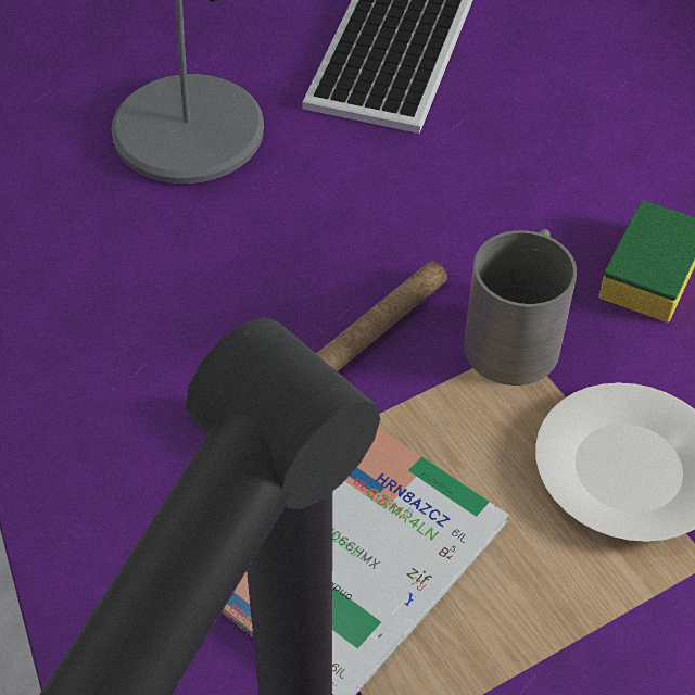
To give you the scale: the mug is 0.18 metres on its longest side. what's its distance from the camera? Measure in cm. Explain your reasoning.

Physical size ≈ 18.0 cm (given)
Opposite edges: (510, 385), (529, 232)
Size in the image = √((529 − 510)² + (385 − 232)²) = 154 px
Focal length ≈ 1400 px
Depth = focal length × physical size ÷ size in the image = 1400 × 18.0 ÷ 154 = 163.6 cm
